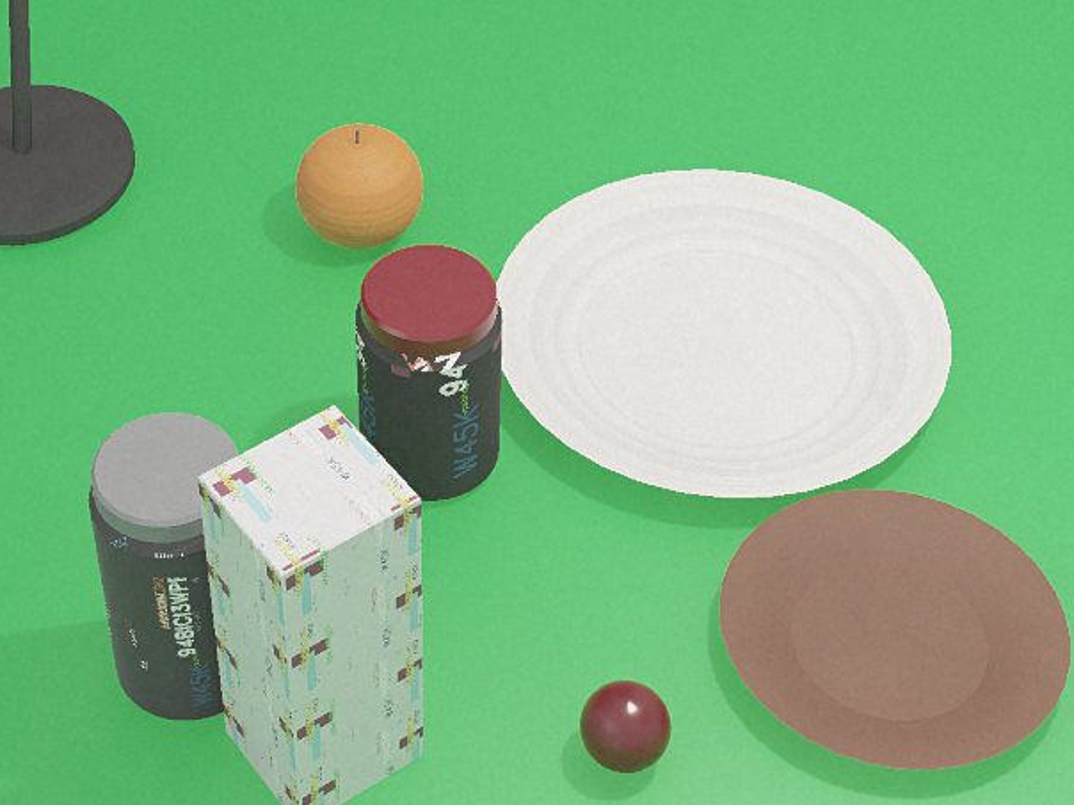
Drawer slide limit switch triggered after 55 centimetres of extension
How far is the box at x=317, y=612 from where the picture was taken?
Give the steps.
Physical size ≈ 9.3 cm
Endpoints: (216, 628), (419, 605)
Apparent size = √((419 − 216)² + (628 − 605)²) = 204 px
Focal length ≈ 2290 px
Depth = focal length × physical size / apparent size = 2290 × 9.3 / 204 = 104.4 cm
